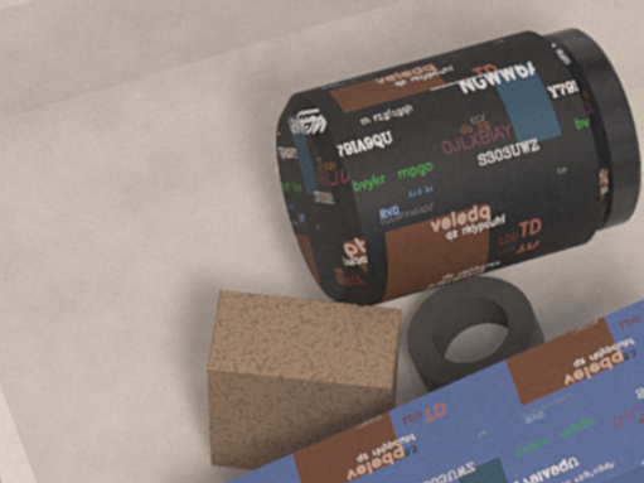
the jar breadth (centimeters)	8.6
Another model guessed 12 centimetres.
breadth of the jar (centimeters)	8.6
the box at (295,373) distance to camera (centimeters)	107
